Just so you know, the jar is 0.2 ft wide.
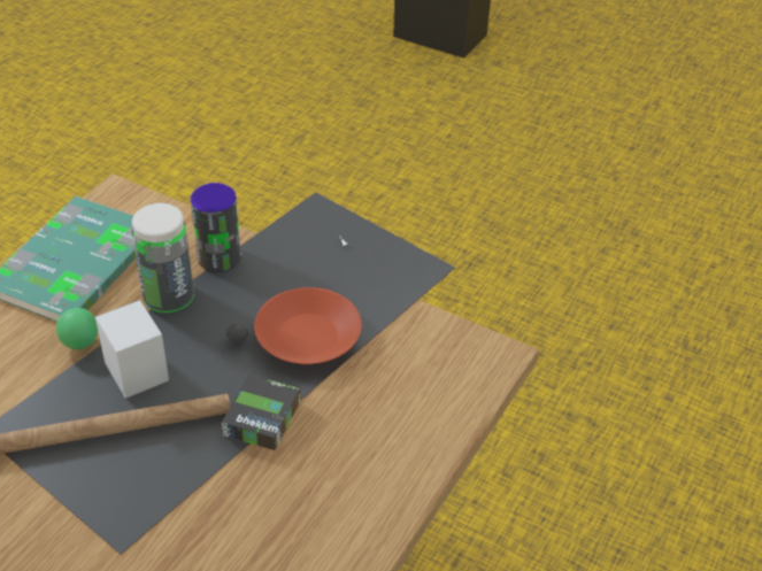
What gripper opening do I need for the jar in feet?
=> 0.2 ft.
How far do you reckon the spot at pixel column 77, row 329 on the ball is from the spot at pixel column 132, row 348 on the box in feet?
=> Approximately 0.3 ft.
